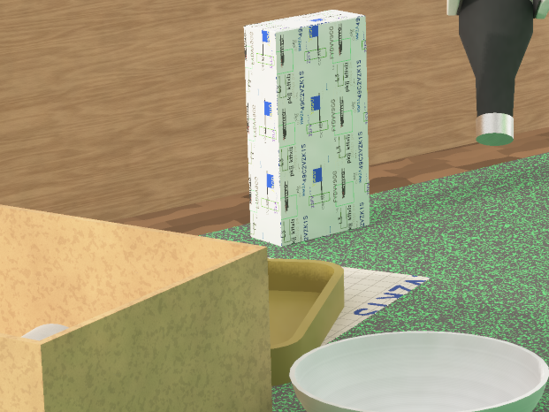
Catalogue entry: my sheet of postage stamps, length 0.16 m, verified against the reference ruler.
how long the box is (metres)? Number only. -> 0.17
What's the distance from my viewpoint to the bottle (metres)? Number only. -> 1.88
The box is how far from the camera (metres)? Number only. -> 1.74
